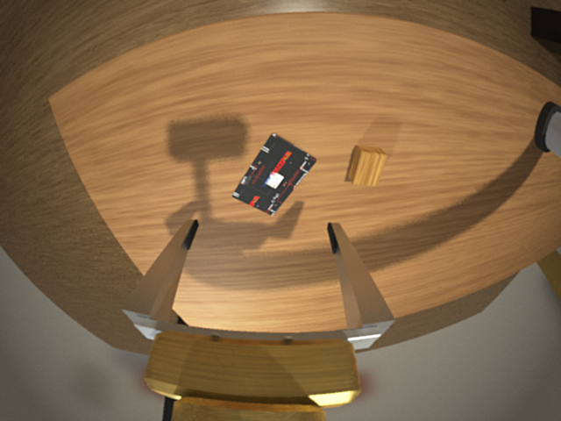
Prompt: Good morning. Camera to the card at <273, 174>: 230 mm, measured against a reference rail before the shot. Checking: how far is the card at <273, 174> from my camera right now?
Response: That's 230 mm.

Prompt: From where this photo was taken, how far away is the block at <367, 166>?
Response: 208 mm.

